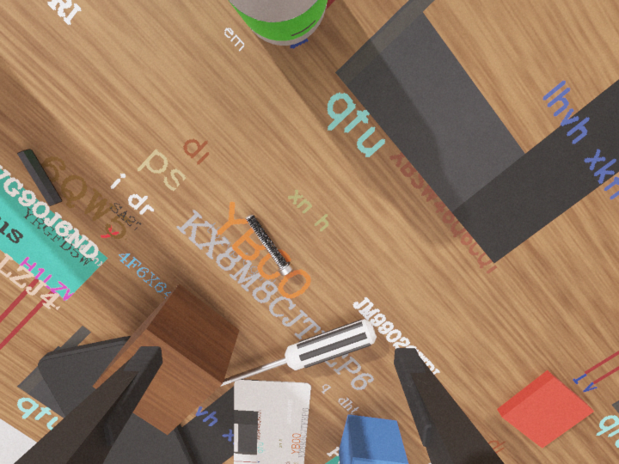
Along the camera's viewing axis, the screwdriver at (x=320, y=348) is 232 millimeters out.
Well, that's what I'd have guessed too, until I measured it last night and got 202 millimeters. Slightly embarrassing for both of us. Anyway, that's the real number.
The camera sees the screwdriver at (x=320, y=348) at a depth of 202 millimeters.
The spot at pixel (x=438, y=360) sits 221 millimeters from the camera.
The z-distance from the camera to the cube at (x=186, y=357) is 168 millimeters.
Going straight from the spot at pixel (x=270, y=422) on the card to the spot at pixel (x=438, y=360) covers 113 millimeters.
